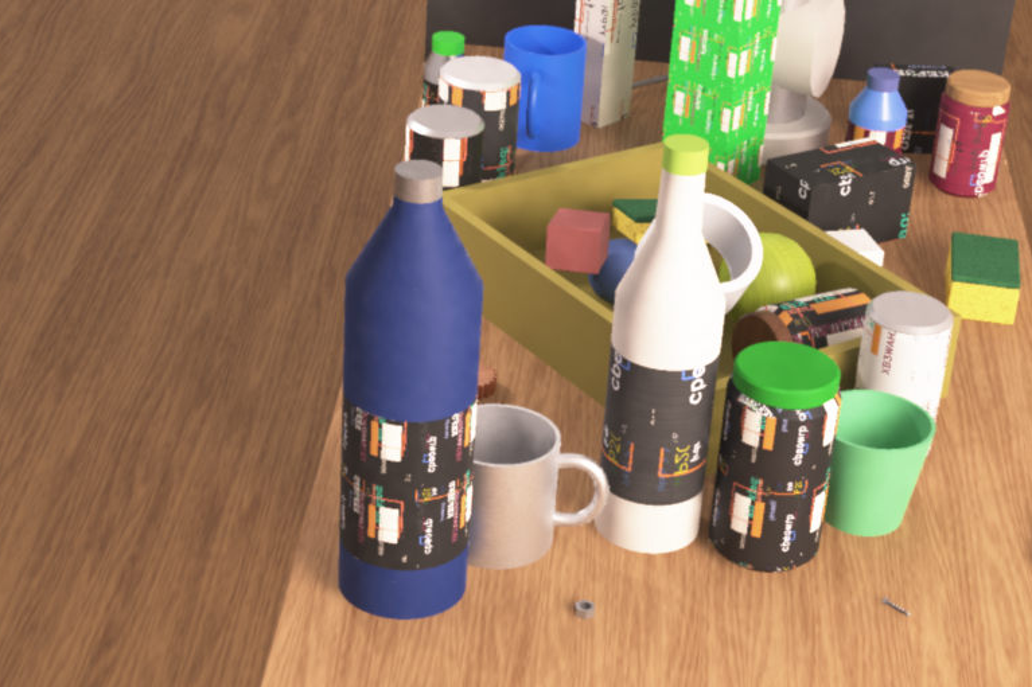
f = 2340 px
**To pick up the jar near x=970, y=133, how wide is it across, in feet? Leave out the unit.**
0.2

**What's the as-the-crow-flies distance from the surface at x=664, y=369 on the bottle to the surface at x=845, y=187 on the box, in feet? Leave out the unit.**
1.8

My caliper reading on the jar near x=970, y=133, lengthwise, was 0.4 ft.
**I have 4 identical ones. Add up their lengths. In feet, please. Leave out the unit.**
1.6

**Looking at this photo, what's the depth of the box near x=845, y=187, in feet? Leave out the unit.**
7

